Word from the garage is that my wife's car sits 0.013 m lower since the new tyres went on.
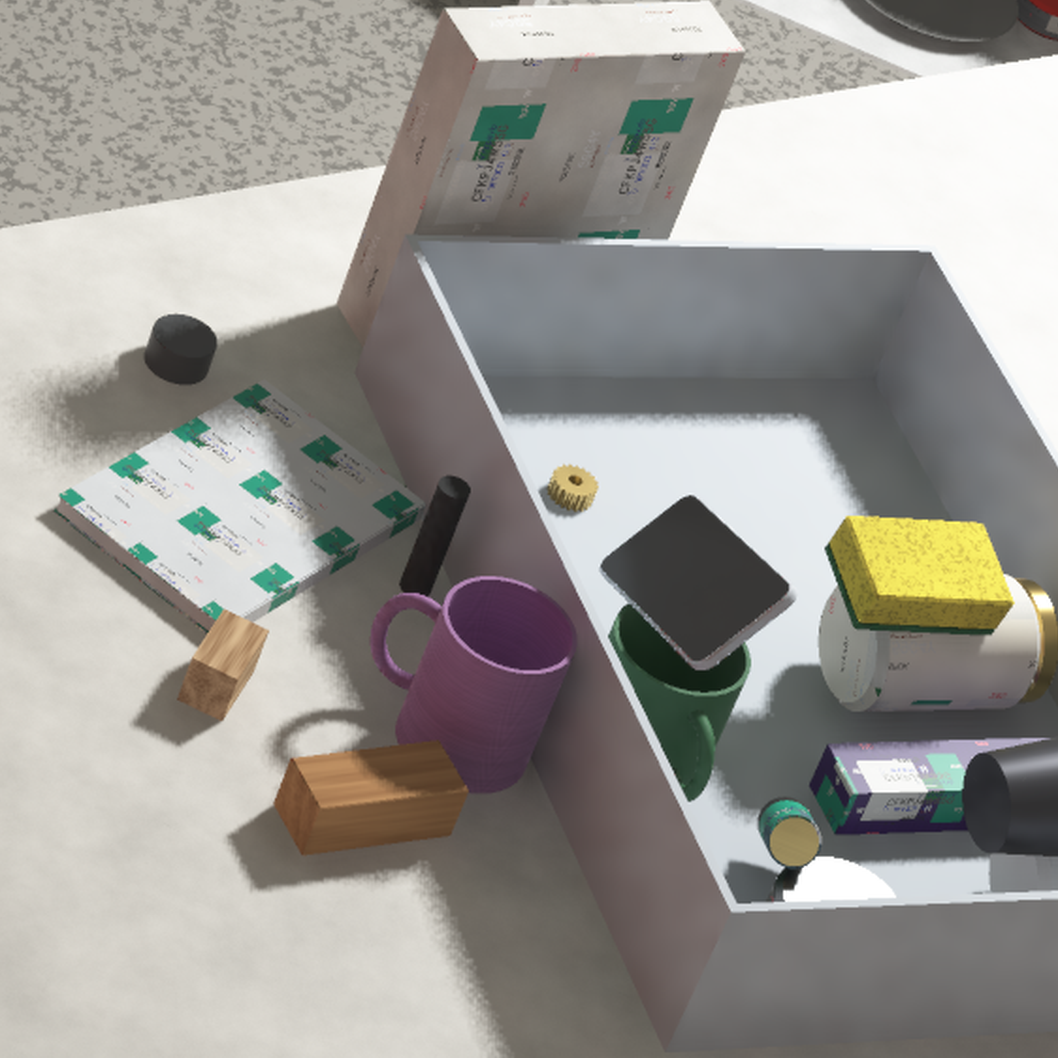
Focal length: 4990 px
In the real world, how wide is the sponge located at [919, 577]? 0.07 m or so.
